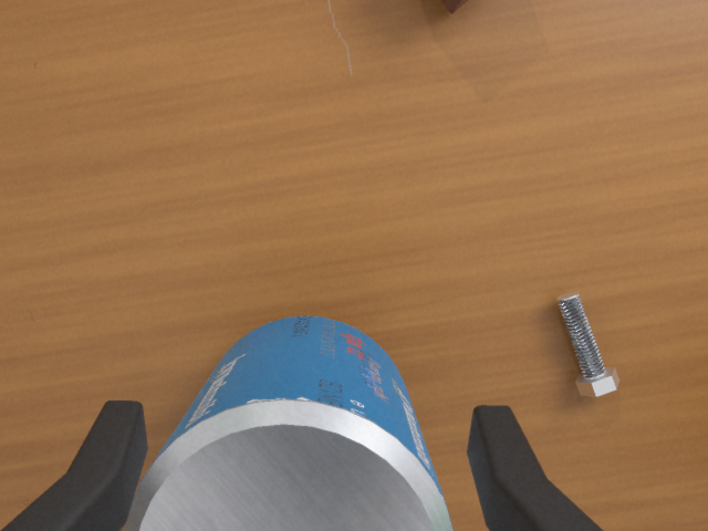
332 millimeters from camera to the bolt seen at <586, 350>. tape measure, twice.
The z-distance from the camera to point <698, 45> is 331 millimeters.
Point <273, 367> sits 241 millimeters from the camera.
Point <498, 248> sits 338 millimeters from the camera.
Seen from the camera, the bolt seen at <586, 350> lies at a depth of 332 millimeters.
